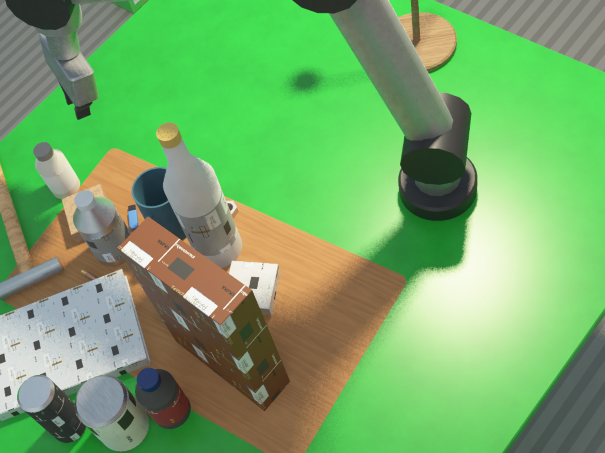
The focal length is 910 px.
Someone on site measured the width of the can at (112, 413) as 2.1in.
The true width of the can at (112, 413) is 2.1in.
